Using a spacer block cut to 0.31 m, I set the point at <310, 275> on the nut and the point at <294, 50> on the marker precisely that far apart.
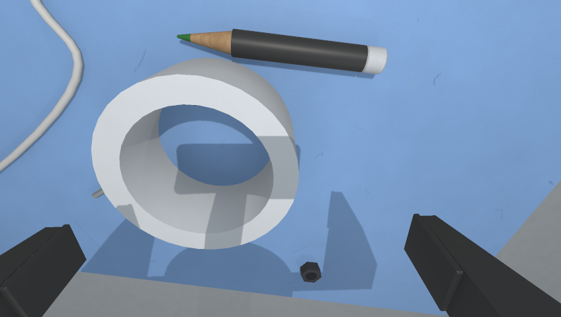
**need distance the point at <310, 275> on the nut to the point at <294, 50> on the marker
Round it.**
0.31 m

